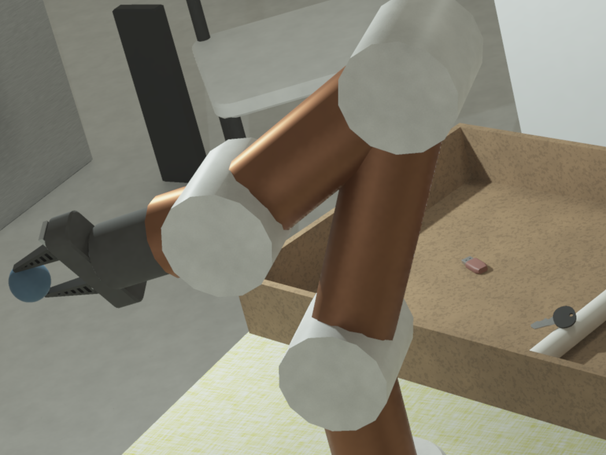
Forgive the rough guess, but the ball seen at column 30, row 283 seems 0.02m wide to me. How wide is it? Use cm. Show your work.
Depth ≈ 174.7 cm
Endpoints: (9, 287), (50, 282)
Apparent size = √((50 − 9)² + (287 − 282)²) = 41 px
Focal length ≈ 1880 px
Real size = depth × apparent size / focal length = 174.7 × 41 / 1880 = 3.8 cm
